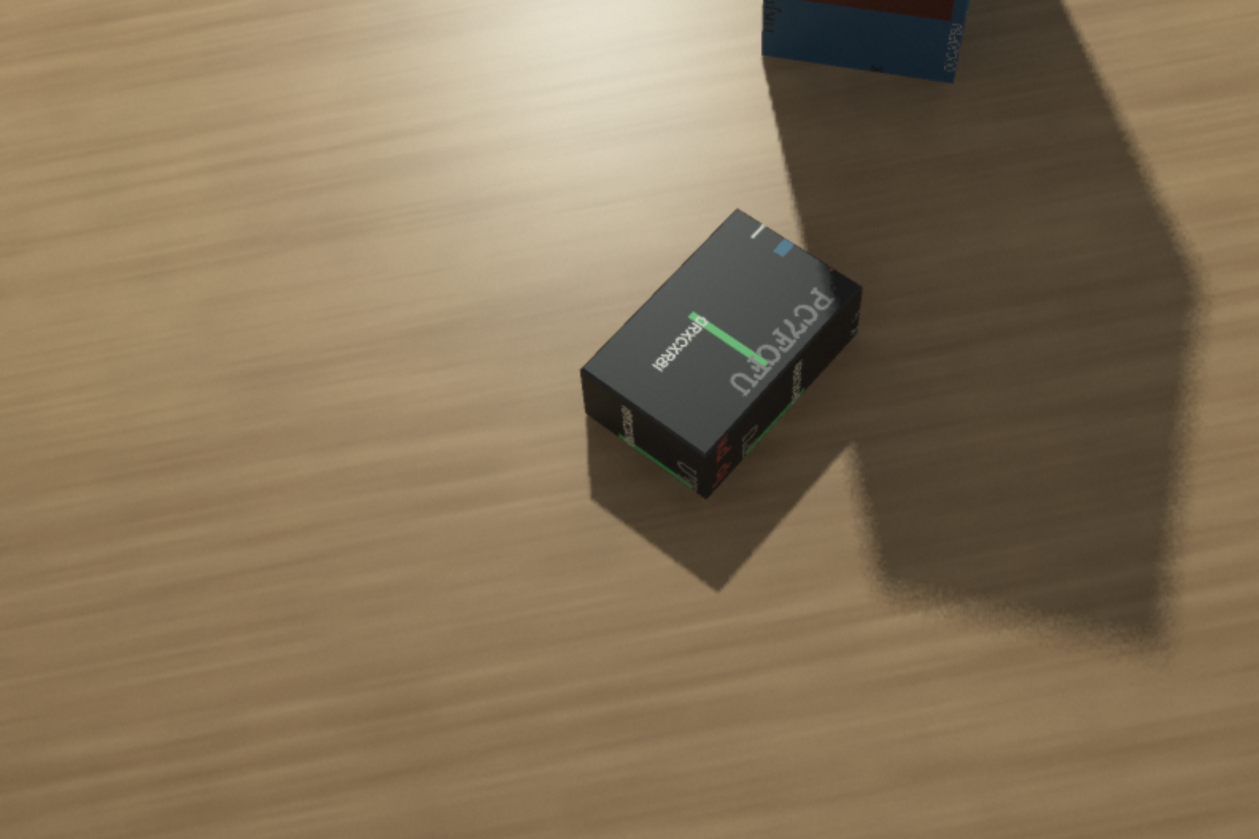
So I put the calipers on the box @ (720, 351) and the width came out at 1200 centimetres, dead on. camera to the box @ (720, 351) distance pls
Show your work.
1200 centimetres can't be right, so I'll go by the picture.
True span ≈ 5.1 cm
Edges: (657, 289), (788, 408)
Apparent span = √((788 − 657)² + (408 − 289)²) = 177 px
Focal length ≈ 1820 px
Depth = focal length × true span / apparent span = 1820 × 5.1 / 177 = 52.4 cm
